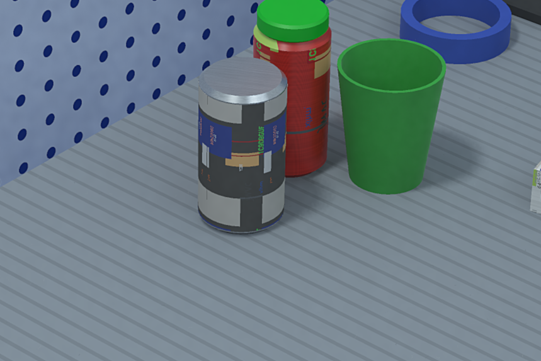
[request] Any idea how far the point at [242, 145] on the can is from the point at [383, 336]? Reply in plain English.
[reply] Looks like 0.6 feet.
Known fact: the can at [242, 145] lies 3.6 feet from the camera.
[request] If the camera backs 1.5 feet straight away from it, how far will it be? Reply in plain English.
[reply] Going by the figure you gave, it's 5.1 feet.
